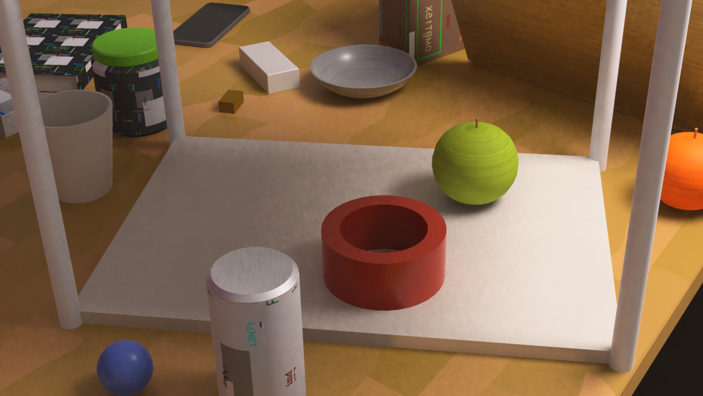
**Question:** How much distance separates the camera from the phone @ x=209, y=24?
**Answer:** Around 56 inches.

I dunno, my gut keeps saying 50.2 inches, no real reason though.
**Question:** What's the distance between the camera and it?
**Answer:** Around 56 inches.

